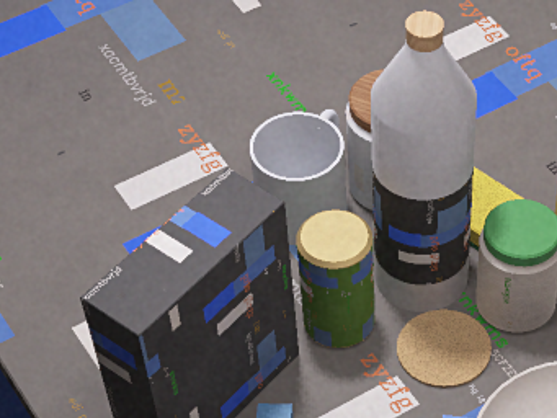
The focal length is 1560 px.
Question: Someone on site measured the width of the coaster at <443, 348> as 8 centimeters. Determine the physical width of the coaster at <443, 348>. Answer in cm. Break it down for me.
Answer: True size = 8.0 cm (given)
So the width is 8.0 cm.
